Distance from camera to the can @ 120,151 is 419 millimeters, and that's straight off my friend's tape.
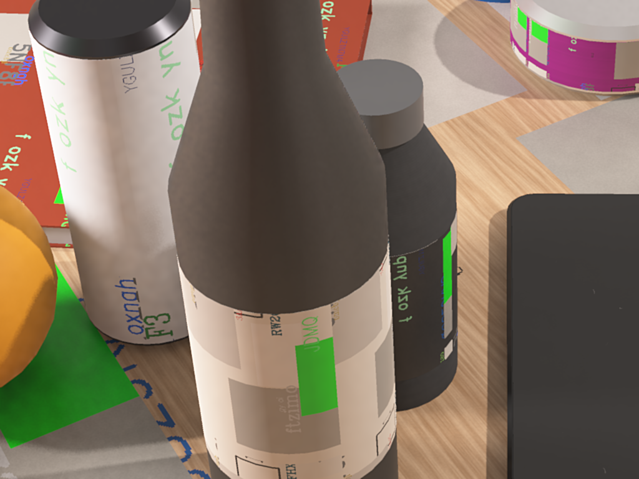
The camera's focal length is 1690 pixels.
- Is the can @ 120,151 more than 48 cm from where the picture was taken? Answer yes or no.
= no
